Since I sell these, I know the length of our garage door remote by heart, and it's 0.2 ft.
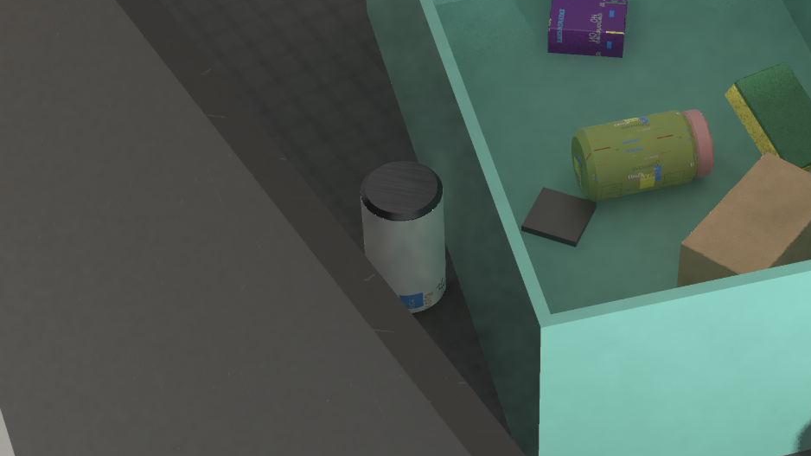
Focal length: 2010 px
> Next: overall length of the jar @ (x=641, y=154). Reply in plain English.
around 0.4 ft
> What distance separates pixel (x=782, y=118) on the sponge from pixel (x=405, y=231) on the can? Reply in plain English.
Straight line: 1.1 ft.
